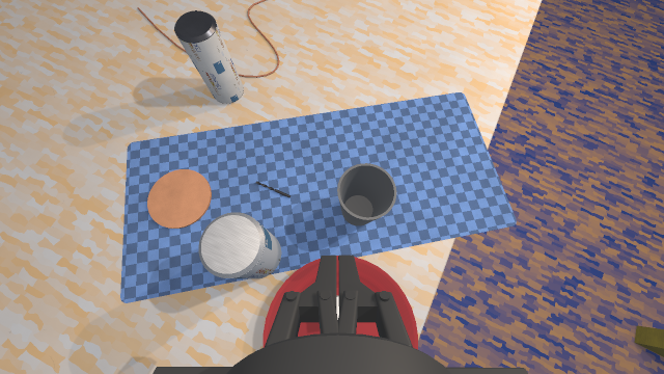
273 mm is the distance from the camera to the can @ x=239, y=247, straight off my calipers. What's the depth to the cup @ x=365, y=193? 406 mm
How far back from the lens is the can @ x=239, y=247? 273 mm
